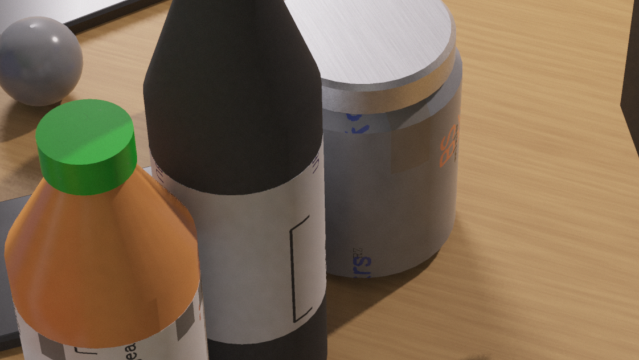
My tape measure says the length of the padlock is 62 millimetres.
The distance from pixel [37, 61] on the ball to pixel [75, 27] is 64 millimetres.
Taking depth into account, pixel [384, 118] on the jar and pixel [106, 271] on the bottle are 147 millimetres apart.
